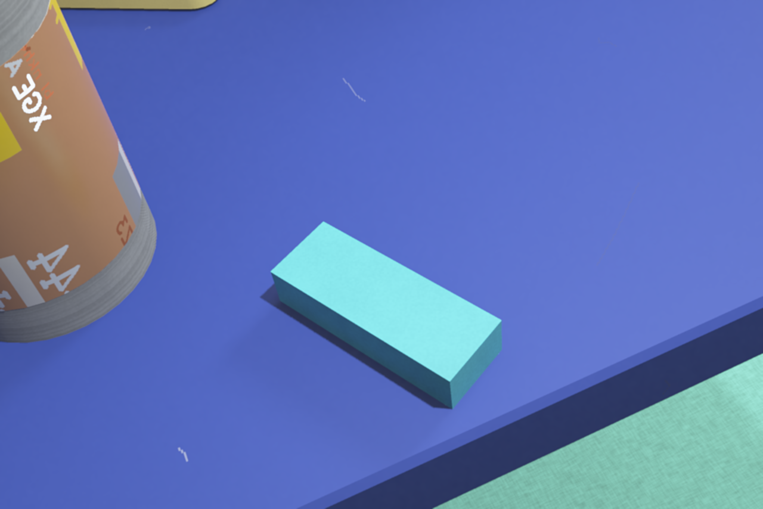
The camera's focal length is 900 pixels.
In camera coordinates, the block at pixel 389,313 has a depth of 8.9 in.
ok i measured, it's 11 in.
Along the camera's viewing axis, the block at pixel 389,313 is 11 in out.
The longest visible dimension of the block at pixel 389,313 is 2.9 in.
